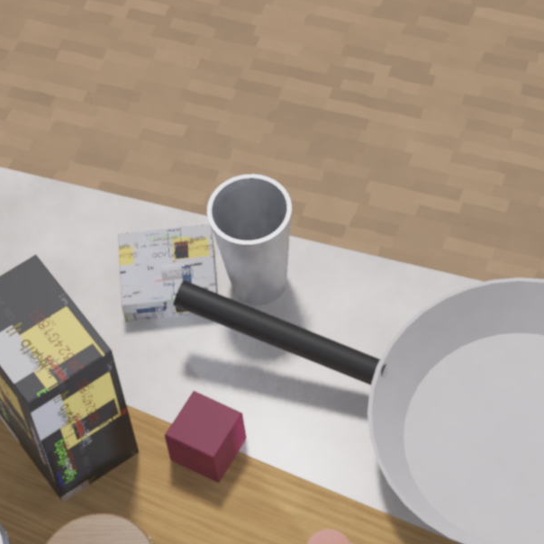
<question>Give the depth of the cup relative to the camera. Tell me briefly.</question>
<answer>It's roughly 1.61 m from the lens.</answer>
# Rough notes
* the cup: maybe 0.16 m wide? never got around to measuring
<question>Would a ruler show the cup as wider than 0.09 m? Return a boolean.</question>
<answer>False</answer>
